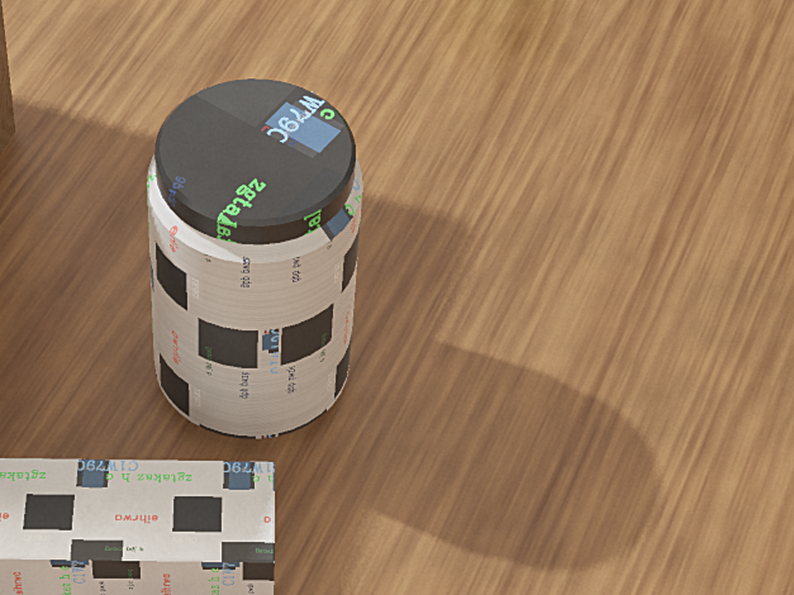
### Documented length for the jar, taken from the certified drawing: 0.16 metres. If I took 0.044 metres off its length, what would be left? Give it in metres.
0.116

